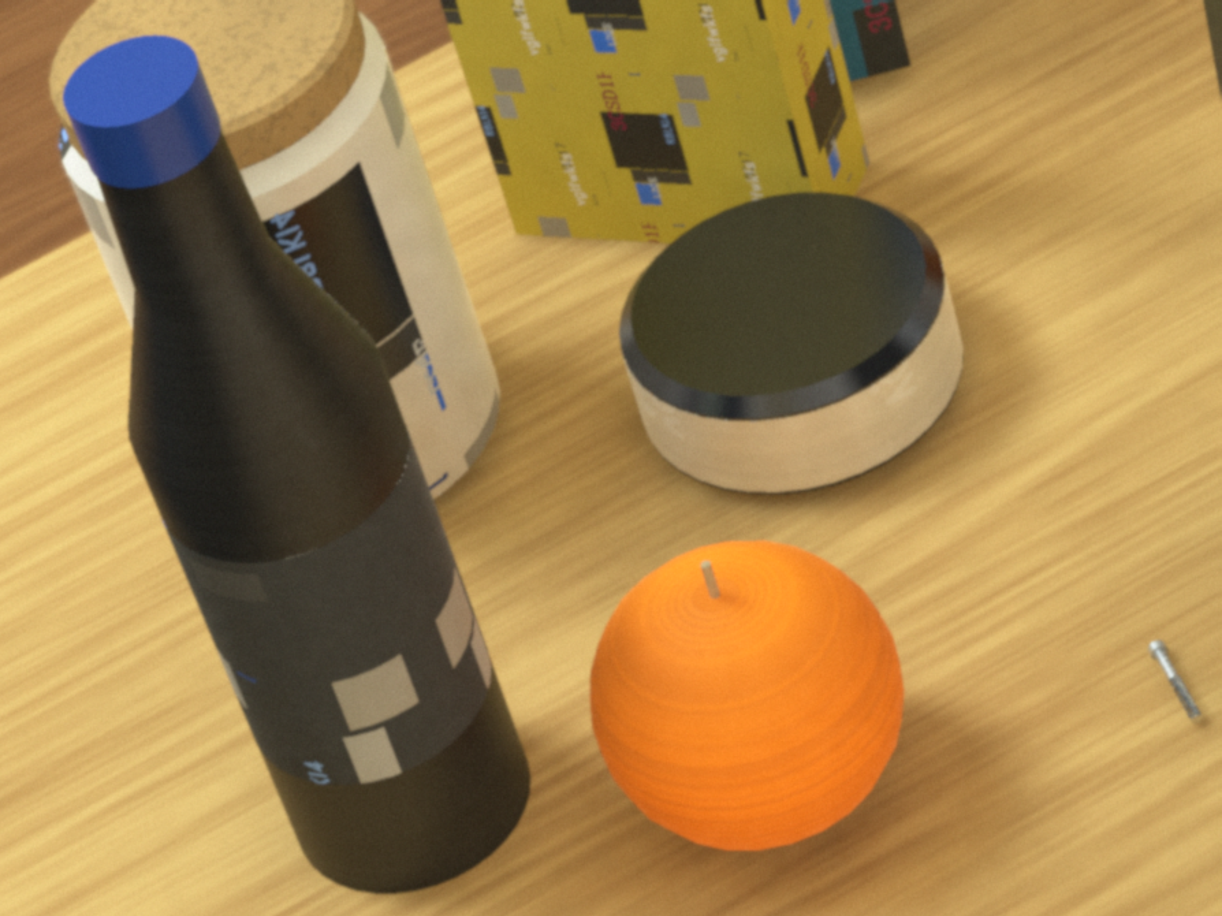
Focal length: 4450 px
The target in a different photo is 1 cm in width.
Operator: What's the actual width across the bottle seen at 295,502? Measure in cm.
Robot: 5.9 cm
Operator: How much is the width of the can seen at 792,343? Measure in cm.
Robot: 8.3 cm
